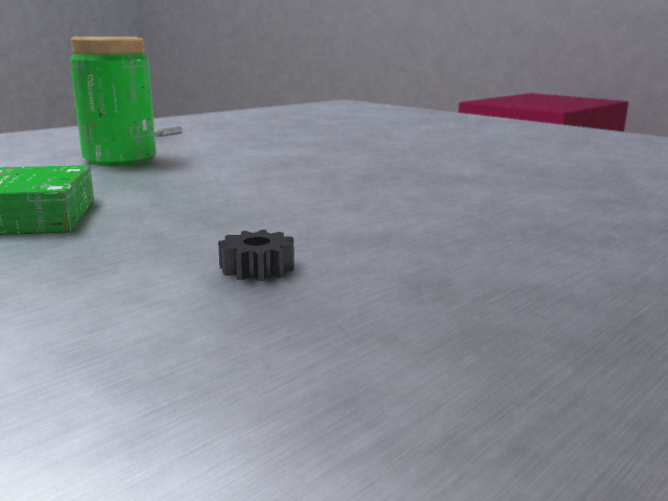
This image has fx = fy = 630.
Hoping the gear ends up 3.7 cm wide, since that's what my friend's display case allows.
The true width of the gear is 4.2 cm.
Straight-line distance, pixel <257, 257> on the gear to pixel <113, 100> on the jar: 34.6 cm.
